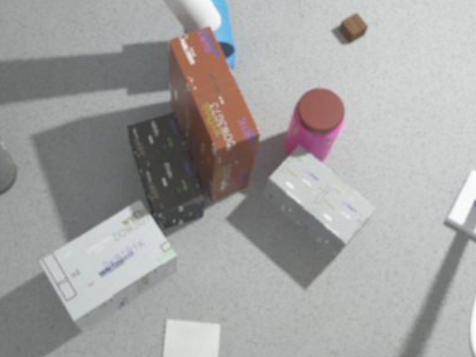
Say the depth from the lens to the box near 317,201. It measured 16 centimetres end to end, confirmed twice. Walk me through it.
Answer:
Physical size: about 16.0 cm (given)
Edges: (278, 168), (355, 234)
Size in pixels = sqrt((355 - 278)^2 + (234 - 168)^2) = 101 px
Focal length: about 790 px
Depth = focal length * physical size / size in pixels = 790 * 16.0 / 101 = 125.1 cm
